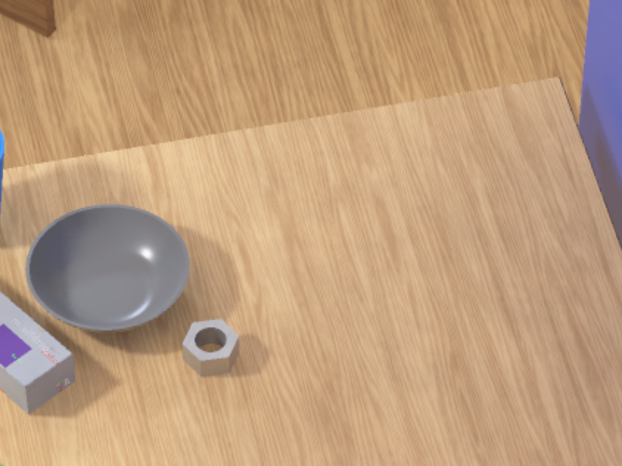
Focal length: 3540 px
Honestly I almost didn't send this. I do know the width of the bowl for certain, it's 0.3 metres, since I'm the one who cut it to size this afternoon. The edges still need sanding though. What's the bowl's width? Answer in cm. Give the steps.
True size ≈ 30.0 cm (as stated)
There's nothing to calculate: the width is 30.0 cm.
